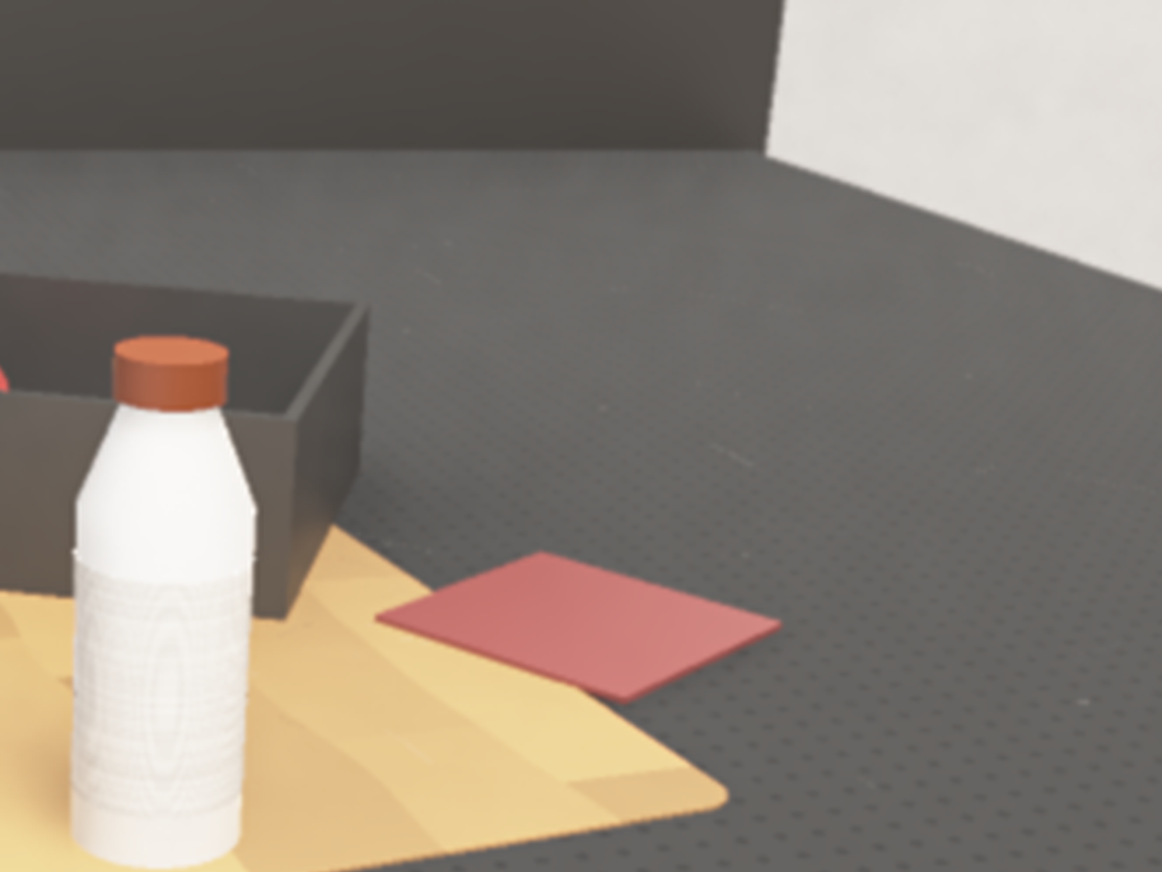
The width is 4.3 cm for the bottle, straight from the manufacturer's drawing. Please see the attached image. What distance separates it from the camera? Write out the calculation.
Physical size: about 4.3 cm (your figure)
Opposite edges: (74, 599), (249, 605)
Size in the image = sqrt((249 - 74)^2 + (605 - 599)^2) = 175 px
Focal length: about 2310 px
Depth = focal length * physical size / size in the image = 2310 * 4.3 / 175 = 56.8 cm
